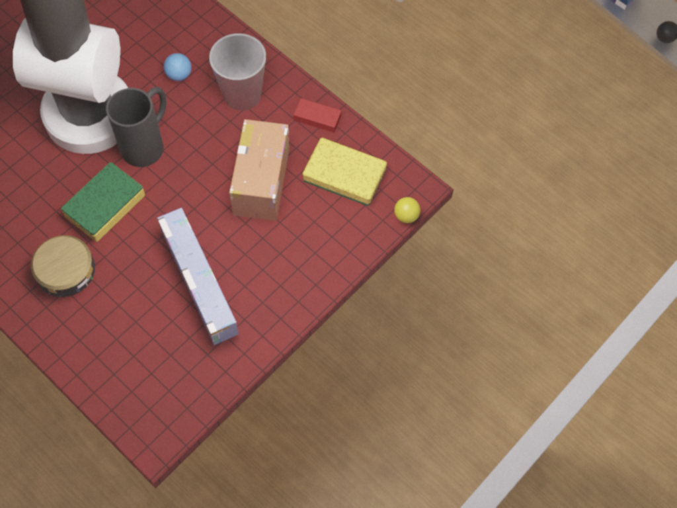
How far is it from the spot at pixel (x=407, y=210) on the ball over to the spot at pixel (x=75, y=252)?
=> 1.6 ft
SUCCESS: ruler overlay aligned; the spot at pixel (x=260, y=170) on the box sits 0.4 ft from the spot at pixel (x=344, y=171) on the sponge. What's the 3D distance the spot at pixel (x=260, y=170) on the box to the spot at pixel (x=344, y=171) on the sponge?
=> 0.4 ft
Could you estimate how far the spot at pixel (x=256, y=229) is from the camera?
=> 4.3 ft
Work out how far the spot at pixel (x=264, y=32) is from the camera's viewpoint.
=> 7.4 ft
